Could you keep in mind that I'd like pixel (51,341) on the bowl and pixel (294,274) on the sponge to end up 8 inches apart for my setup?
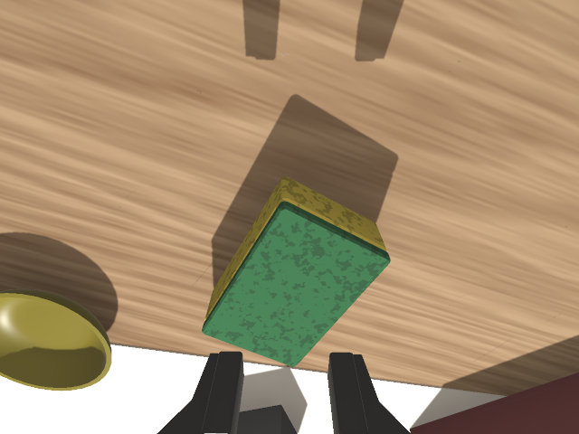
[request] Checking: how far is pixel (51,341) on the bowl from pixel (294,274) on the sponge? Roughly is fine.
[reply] About 7 inches apart.
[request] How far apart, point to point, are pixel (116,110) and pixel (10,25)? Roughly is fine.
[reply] Estimated: 2 inches.
